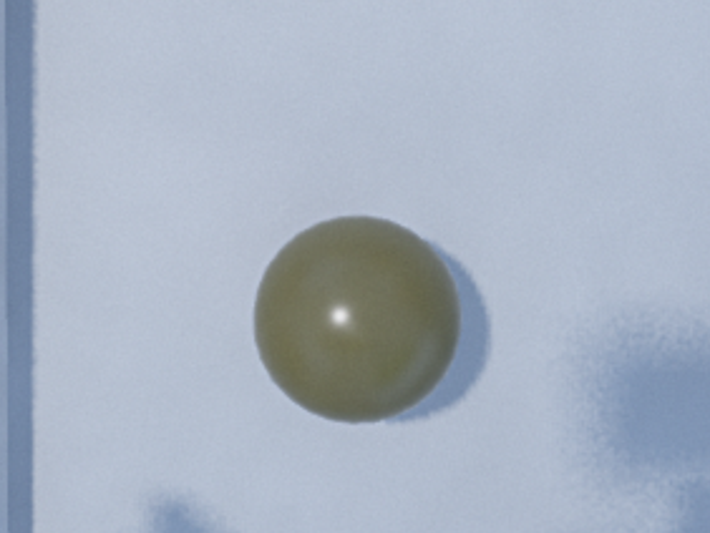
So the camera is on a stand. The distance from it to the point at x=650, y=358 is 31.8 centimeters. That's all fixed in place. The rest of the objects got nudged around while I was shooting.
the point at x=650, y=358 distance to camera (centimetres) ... 31.8
